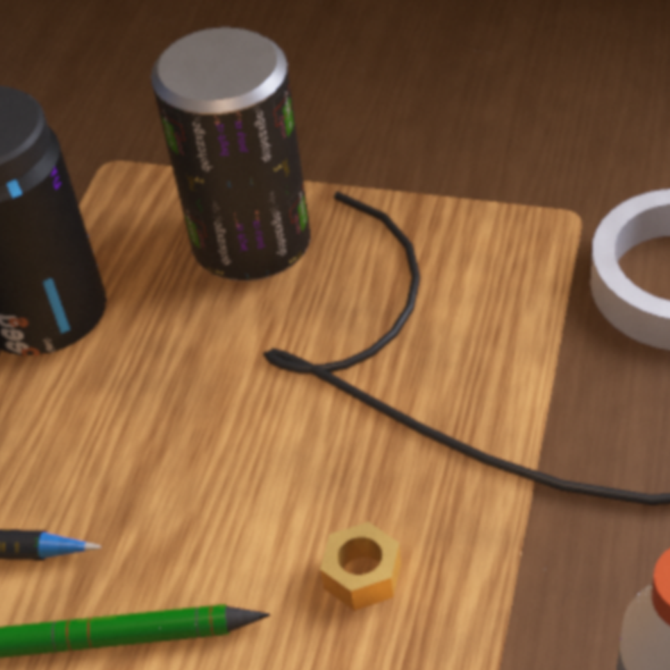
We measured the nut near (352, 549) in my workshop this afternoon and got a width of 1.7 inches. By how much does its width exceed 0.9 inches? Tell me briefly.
It works out to 0.8 inches.
